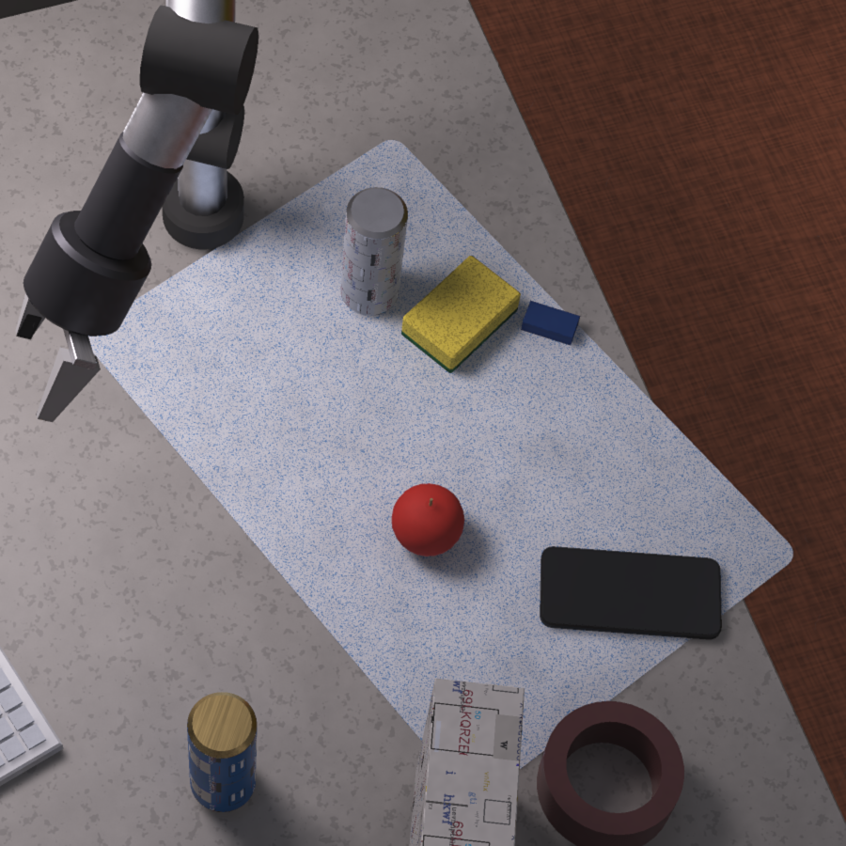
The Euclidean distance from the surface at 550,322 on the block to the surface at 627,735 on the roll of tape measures 40 cm.
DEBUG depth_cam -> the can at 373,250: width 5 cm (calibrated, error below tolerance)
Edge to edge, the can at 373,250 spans 5 cm.
